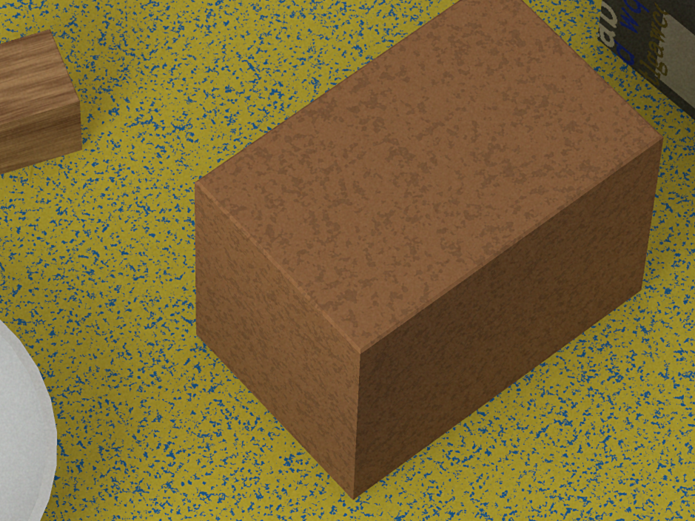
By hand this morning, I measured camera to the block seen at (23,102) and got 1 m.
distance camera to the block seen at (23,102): 1 m.
